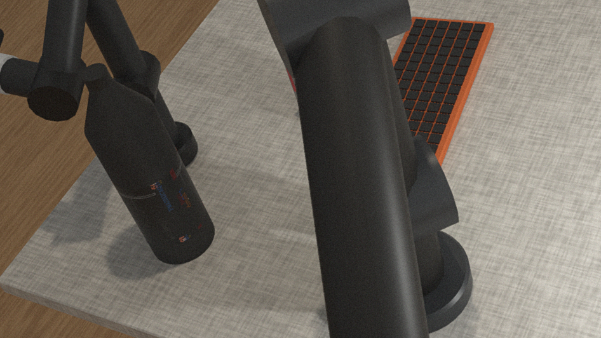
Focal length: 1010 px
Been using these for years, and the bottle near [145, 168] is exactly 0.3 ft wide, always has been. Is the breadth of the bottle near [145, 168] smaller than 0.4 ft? Yes
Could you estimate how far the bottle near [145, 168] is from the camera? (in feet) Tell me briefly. Measured from the camera, the bottle near [145, 168] is 4.3 ft away.
